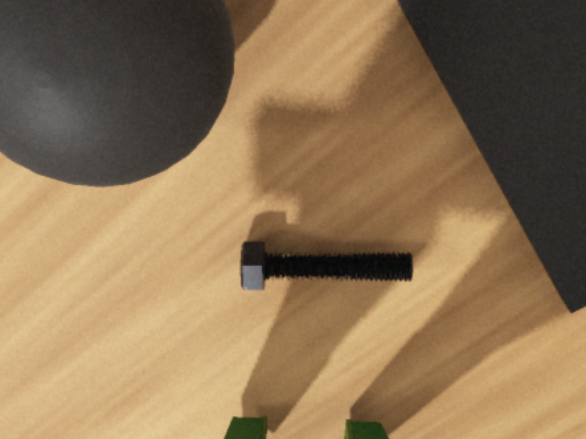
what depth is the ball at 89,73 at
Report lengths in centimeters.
7.3 cm.
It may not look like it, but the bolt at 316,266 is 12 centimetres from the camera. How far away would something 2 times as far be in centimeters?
24 cm.
